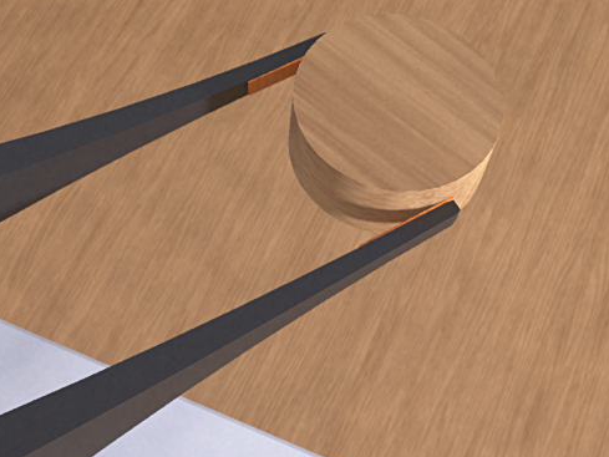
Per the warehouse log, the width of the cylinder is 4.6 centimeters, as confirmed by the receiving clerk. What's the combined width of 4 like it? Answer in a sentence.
Going by the figure you gave, it's 18.4 centimeters.
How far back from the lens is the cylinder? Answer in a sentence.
The depth of the cylinder is 25.5 centimeters.
